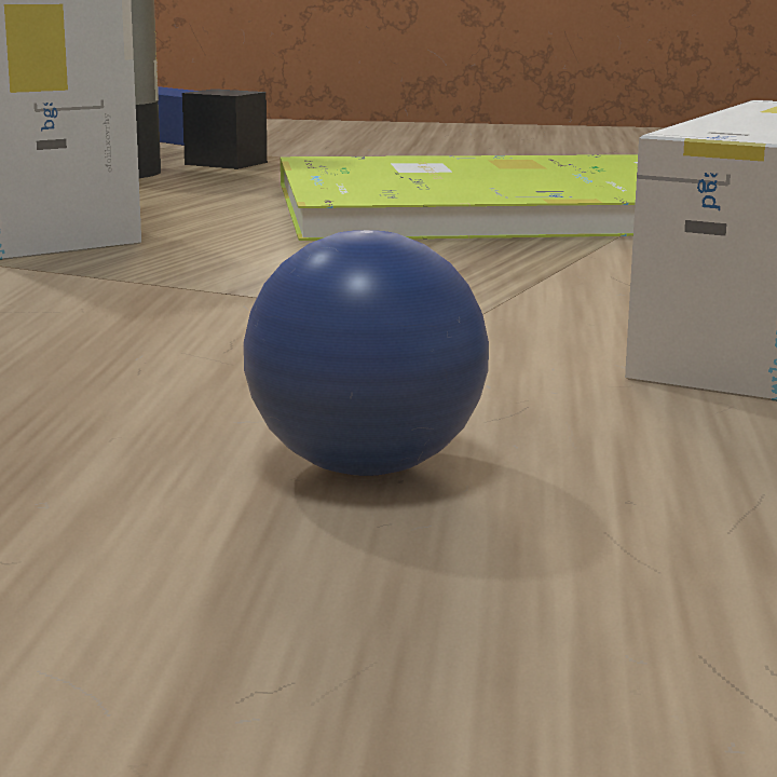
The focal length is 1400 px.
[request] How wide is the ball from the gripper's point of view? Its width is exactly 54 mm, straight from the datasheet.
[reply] 54 mm
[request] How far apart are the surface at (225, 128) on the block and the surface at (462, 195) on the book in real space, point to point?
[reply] 225 mm
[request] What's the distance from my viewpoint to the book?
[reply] 629 mm
